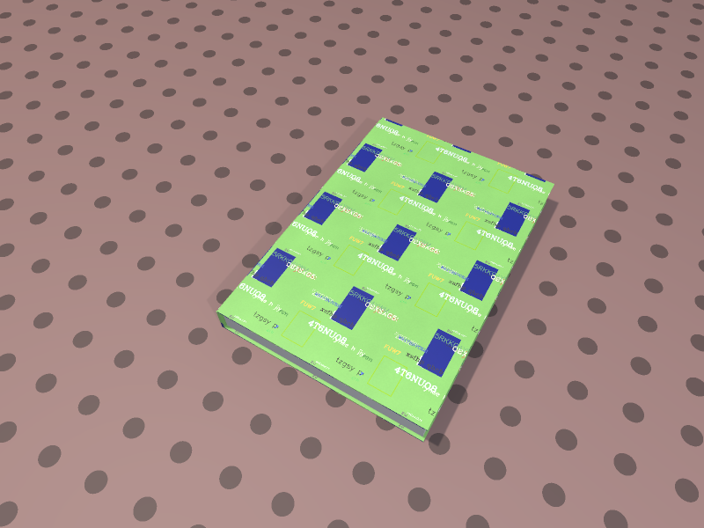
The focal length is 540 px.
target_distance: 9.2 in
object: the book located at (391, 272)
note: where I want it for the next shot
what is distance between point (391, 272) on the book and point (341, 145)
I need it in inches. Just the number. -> 5.4
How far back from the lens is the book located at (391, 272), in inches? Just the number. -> 12.7
